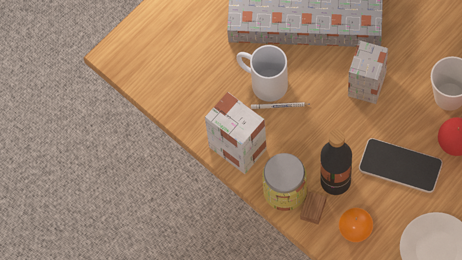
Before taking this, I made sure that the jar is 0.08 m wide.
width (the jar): 0.08 m.
